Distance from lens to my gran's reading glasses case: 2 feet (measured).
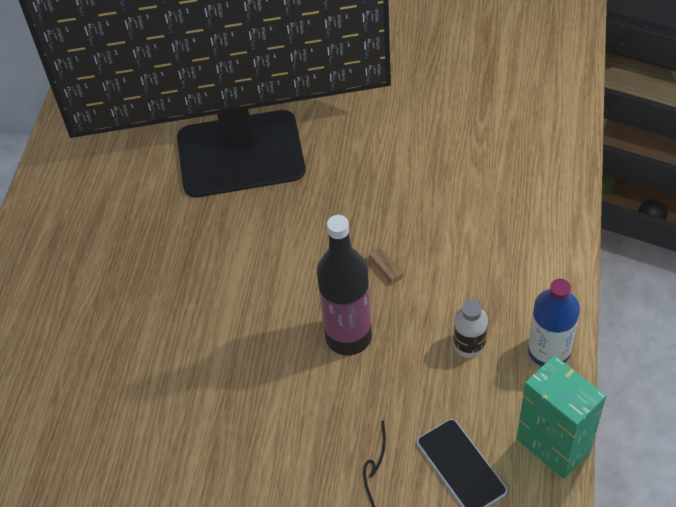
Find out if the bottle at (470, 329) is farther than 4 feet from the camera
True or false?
true
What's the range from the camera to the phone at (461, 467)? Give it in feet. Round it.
about 6 feet
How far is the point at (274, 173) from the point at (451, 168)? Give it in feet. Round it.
about 1 foot
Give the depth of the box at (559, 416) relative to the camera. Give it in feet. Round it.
about 5 feet
